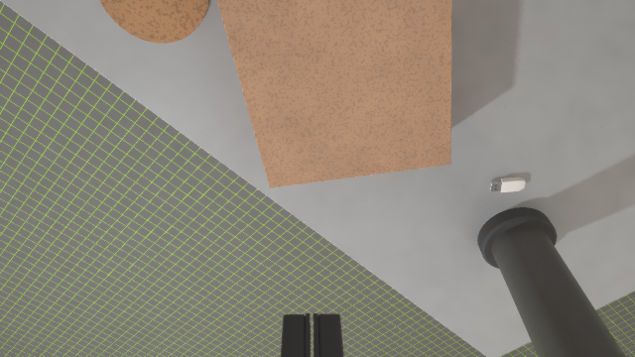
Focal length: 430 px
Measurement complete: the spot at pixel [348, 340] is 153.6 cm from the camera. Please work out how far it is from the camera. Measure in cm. 153.6 cm.
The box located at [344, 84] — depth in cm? 31.9 cm.
